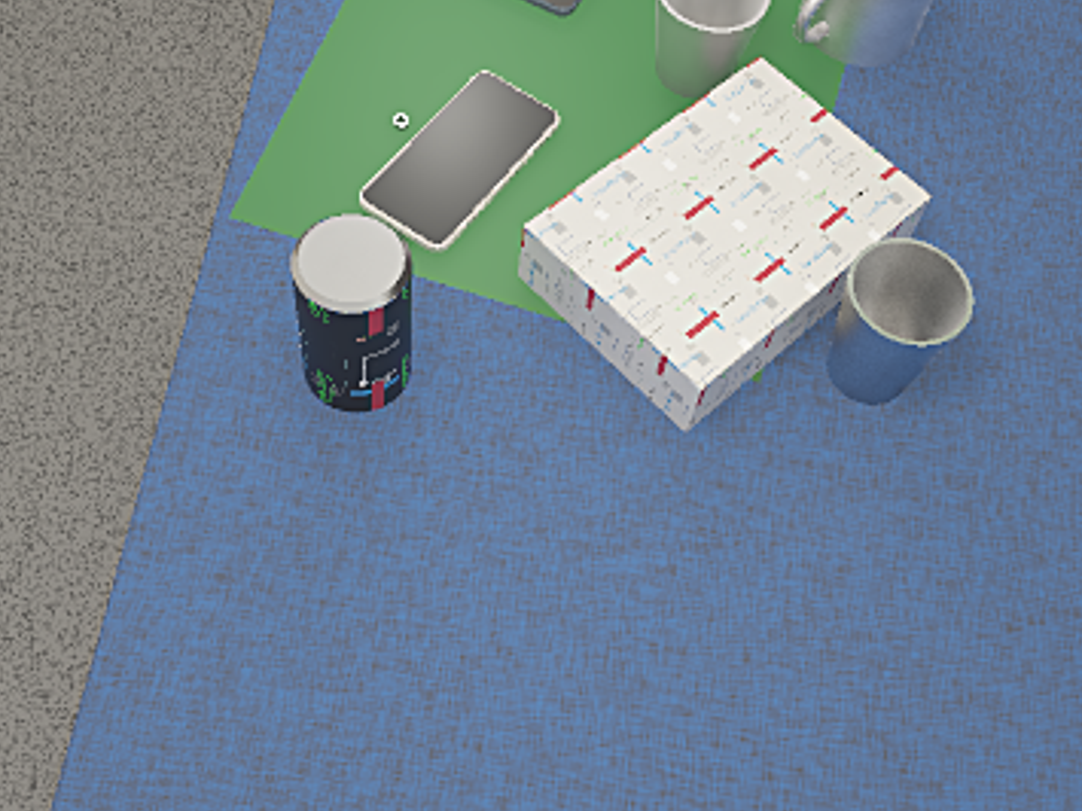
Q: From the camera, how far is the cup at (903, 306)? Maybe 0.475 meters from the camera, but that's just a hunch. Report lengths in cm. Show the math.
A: Real size ~ 10.1 cm
Opposite edges: (831, 371), (947, 255)
Size in pixels = sqrt((947 - 831)**2 + (371 - 255)**2) = 164 px
Focal length ~ 1420 px
Depth = focal length * real size / size in pixels = 1420 * 10.1 / 164 = 87.5 cm
